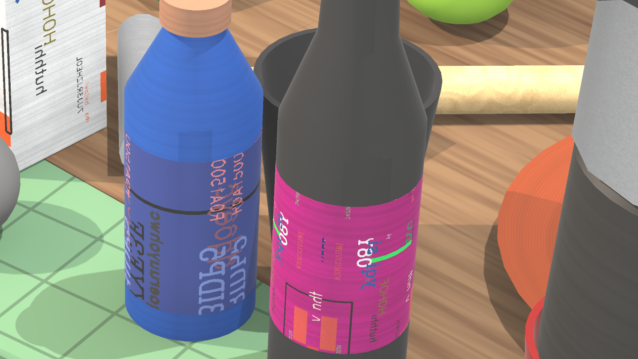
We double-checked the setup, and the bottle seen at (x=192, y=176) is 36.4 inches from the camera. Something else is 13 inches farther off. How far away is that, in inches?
49.4 inches
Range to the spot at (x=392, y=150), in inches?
Approx. 33.8 inches
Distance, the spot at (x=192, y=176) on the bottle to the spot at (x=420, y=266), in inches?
Approx. 5.9 inches
